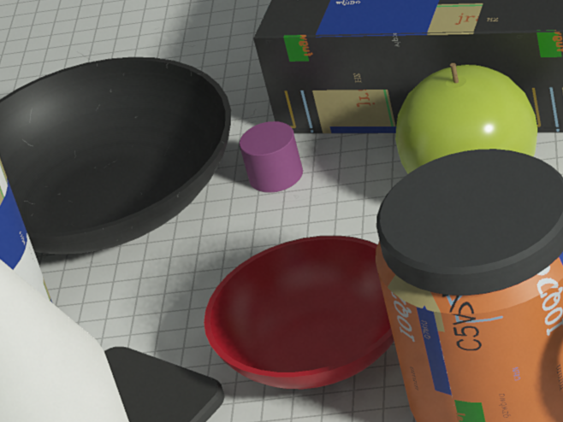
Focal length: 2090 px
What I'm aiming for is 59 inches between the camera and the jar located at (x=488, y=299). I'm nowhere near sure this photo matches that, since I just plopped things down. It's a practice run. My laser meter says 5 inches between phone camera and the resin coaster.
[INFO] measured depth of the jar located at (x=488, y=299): 33 inches
